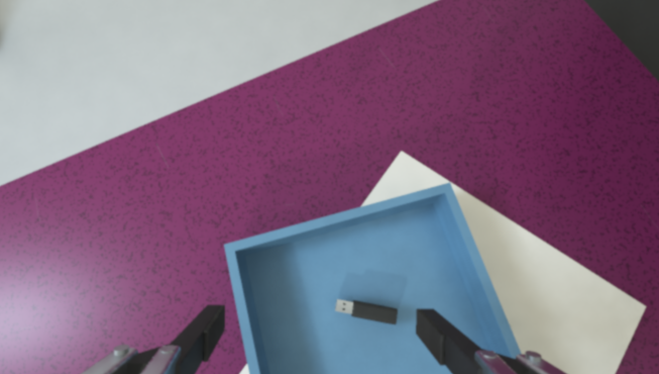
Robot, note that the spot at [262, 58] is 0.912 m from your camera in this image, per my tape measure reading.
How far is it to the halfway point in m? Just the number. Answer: 0.456
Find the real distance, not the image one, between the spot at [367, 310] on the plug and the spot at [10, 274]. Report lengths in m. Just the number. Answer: 0.239
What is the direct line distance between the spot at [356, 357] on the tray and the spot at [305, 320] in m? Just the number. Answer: 0.037
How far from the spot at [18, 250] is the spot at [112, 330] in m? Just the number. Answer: 0.091
